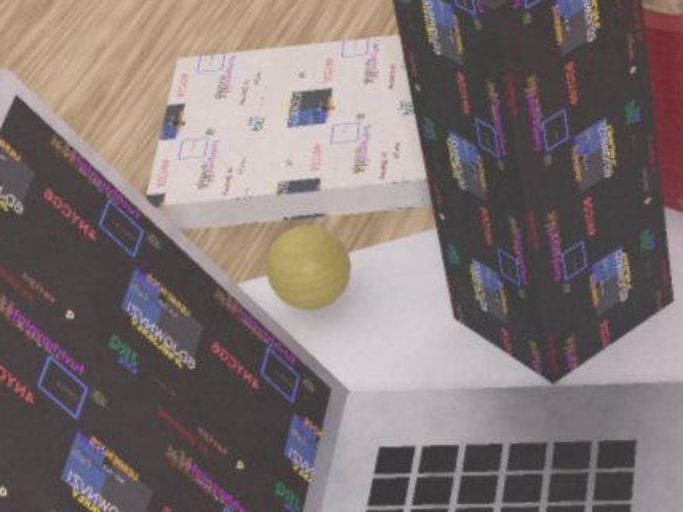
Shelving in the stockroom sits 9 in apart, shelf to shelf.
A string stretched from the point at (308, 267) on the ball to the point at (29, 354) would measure 9 in.
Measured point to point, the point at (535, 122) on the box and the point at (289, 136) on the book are 10 in apart.
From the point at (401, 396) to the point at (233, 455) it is 4 in.
